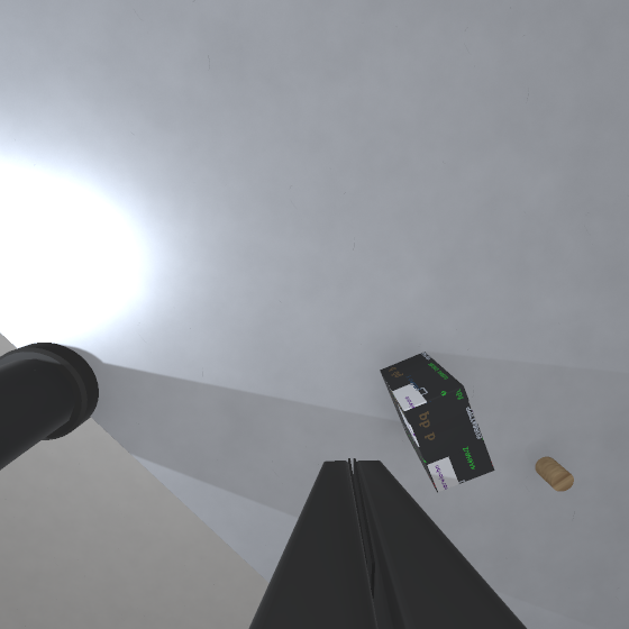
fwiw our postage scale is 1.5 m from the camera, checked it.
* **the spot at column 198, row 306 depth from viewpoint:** 0.305 m
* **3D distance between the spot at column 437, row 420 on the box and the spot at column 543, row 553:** 0.273 m
